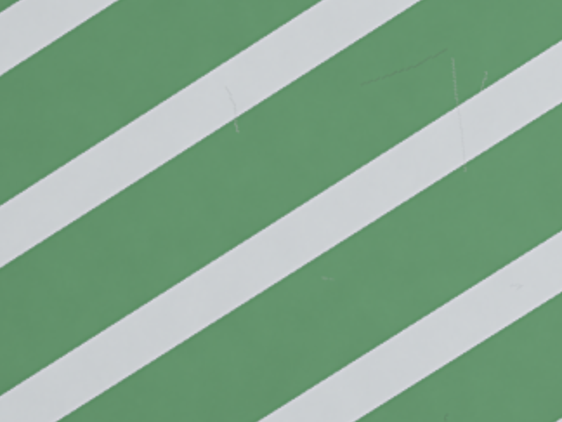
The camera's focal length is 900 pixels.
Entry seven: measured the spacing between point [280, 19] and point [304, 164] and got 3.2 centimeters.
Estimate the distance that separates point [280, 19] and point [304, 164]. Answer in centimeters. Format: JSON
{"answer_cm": 3.2}
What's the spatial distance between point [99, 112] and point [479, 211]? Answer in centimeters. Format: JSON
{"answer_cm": 8.7}
